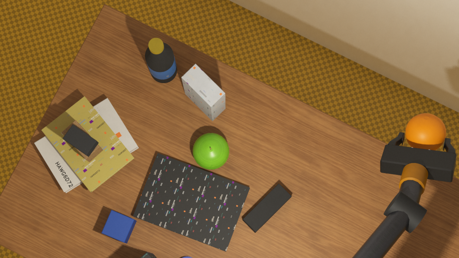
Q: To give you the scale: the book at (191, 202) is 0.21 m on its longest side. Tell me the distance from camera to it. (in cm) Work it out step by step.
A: Actual span = 21.0 cm (your figure)
Opposite edges: (145, 184), (237, 219)
Span in the image = sqrt((237 - 145)^2 + (219 - 184)^2) = 98 px
Focal length: about 930 px
Distance from the camera = focal length * actual span / span in the image = 930 * 21.0 / 98 = 199.3 cm
